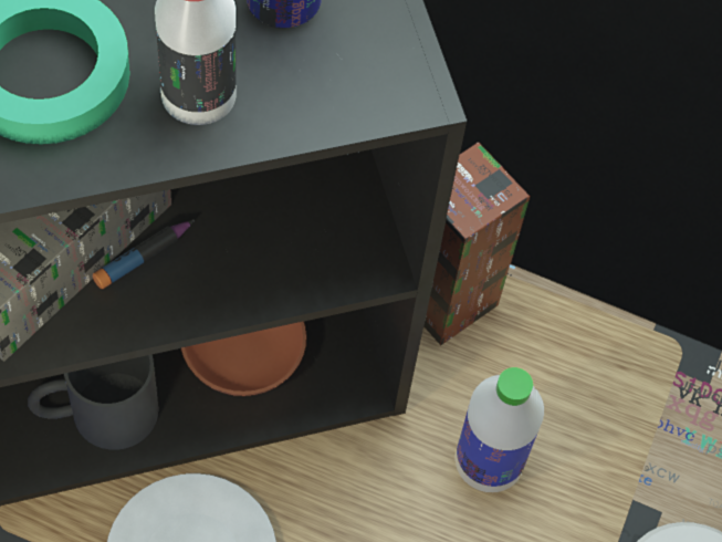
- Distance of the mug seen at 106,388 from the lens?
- 60.3 inches.
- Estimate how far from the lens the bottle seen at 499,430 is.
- 55.7 inches.
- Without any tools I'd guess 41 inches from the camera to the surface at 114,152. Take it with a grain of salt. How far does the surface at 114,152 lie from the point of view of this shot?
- 43.2 inches.
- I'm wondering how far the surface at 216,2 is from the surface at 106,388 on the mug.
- 23.5 inches.
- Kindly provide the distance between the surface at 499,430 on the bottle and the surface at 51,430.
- 16.4 inches.
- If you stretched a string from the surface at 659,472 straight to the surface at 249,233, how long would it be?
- 18.6 inches.
